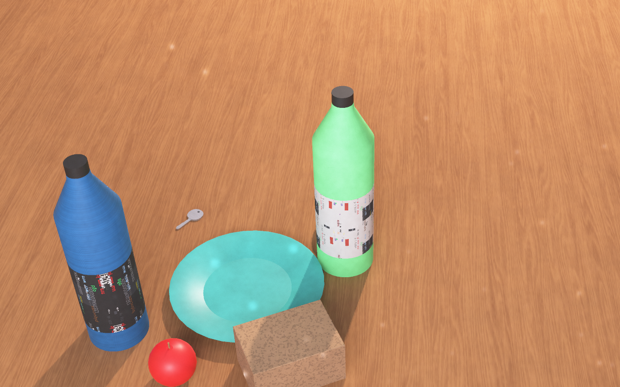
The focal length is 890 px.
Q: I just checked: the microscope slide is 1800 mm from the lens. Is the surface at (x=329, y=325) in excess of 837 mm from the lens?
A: Yes.
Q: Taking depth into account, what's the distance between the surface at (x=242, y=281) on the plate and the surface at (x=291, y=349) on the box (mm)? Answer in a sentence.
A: A straight line from the surface at (x=242, y=281) on the plate to the surface at (x=291, y=349) on the box would be 218 mm long.
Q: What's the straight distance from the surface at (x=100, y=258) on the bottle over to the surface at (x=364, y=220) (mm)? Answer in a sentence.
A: As the crow flies, the surface at (x=100, y=258) on the bottle to the surface at (x=364, y=220) is 385 mm.
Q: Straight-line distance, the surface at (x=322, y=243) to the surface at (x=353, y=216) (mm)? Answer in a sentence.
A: From the surface at (x=322, y=243) to the surface at (x=353, y=216) it is 82 mm.
